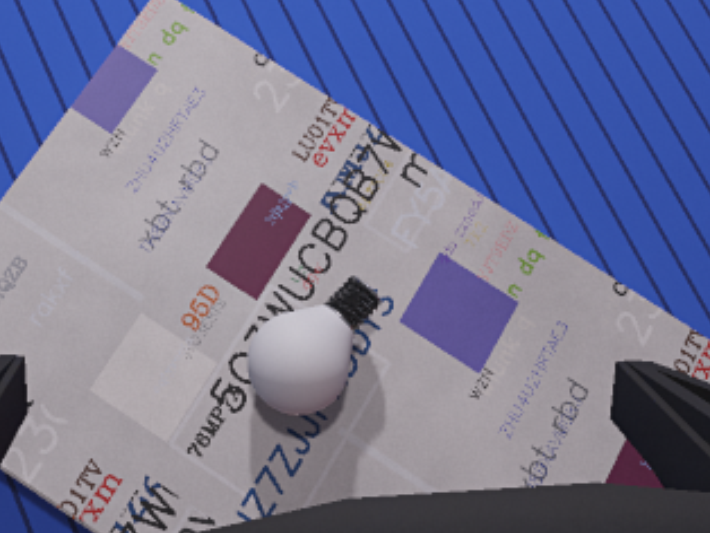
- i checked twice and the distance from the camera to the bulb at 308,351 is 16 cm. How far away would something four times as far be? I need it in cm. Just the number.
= 64
